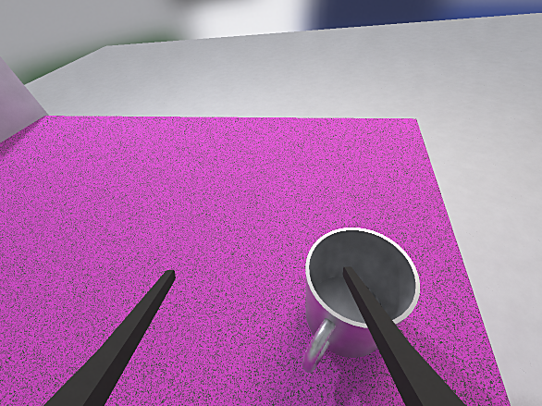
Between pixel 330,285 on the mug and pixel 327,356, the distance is 7.6 cm.
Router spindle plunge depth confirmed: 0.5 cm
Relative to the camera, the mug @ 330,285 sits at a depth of 29.7 cm.
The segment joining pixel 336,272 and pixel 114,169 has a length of 50.8 cm.
